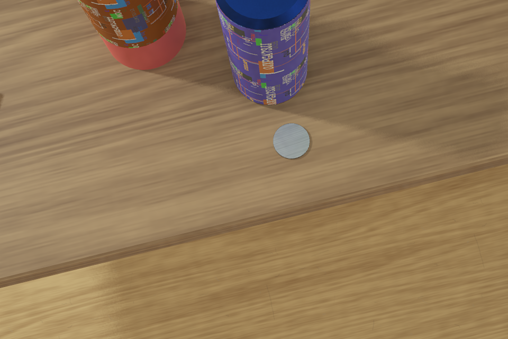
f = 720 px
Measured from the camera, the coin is 19.7 in away.
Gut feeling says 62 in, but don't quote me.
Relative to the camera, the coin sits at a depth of 19.7 in.
